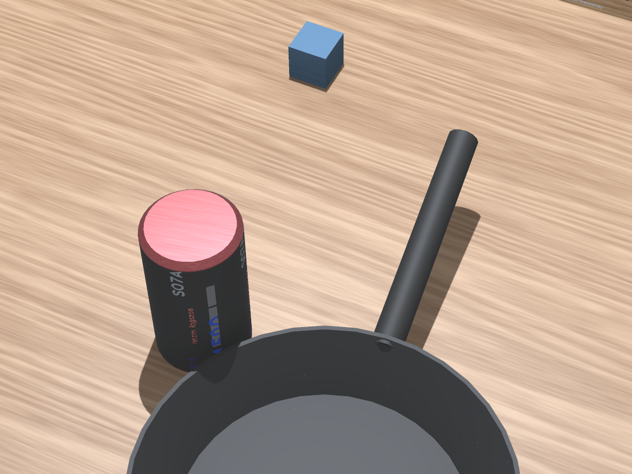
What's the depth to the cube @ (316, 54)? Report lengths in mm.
1102

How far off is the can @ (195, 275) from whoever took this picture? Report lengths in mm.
866

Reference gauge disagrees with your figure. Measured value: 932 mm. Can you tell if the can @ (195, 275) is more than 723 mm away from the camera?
Yes

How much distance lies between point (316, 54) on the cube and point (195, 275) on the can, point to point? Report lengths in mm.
320

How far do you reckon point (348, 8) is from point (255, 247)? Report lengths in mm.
285

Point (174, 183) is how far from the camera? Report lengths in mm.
1144

